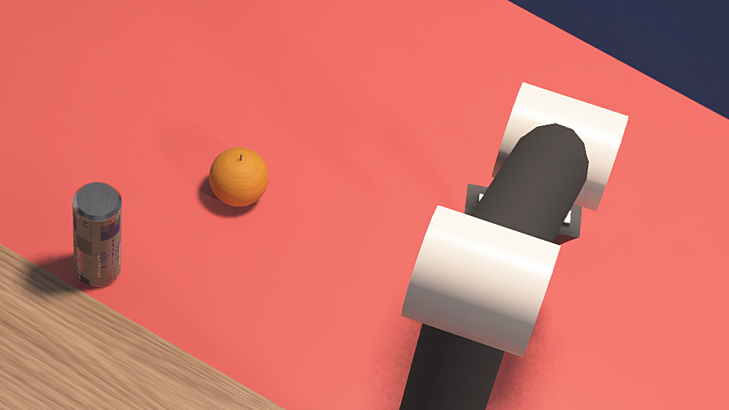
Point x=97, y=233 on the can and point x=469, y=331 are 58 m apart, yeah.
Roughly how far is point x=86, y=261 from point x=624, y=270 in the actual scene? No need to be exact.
It's about 63 cm.
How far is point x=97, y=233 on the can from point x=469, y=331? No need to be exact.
That 58 m doesn't fit this picture. I'd estimate 58 cm.
